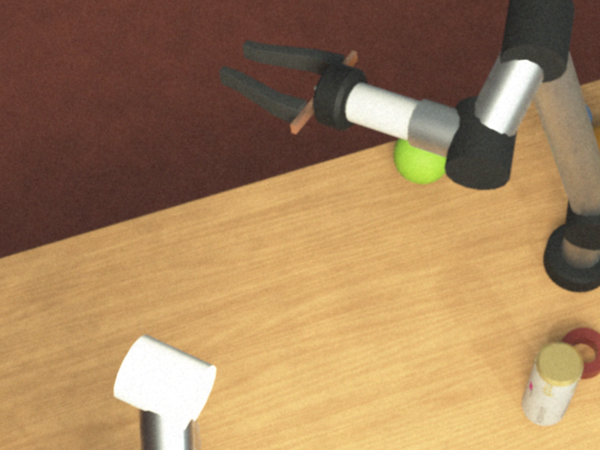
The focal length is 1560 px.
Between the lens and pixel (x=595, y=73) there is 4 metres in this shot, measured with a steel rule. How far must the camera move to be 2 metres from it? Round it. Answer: 2 metres
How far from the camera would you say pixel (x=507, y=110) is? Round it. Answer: 2 metres
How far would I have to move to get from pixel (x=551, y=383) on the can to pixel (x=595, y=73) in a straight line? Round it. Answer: 1.9 metres
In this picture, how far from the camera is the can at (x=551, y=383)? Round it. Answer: 2.2 metres
